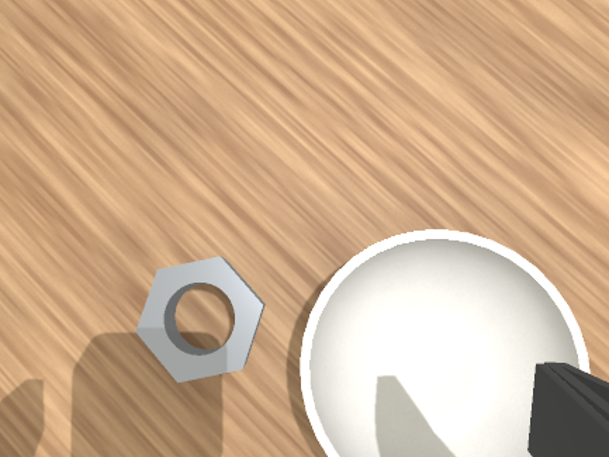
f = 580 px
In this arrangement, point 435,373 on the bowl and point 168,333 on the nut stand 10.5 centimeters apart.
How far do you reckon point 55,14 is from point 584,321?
From point 55,14 to point 584,321 it is 26.1 centimeters.
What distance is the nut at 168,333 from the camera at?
The range from the camera to the nut at 168,333 is 21.9 centimeters.
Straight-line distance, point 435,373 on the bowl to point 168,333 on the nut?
Between point 435,373 on the bowl and point 168,333 on the nut, the distance is 10.5 centimeters.
